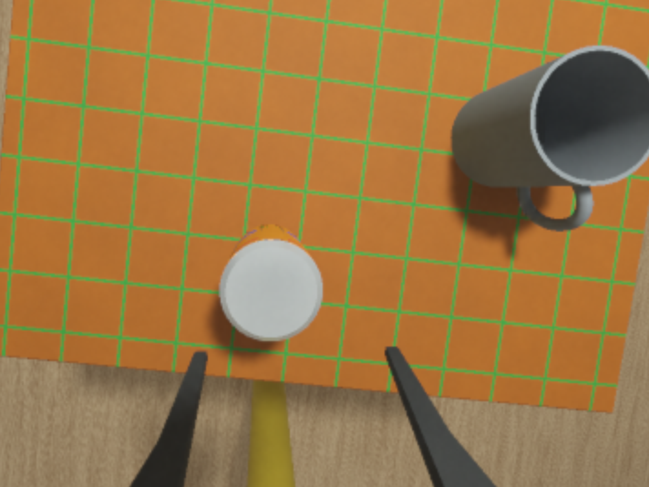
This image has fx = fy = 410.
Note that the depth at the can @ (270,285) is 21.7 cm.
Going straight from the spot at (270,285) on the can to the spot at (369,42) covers 20.9 cm.
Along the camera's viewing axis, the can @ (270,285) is 21.7 cm out.
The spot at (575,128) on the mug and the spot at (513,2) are 11.1 cm apart.
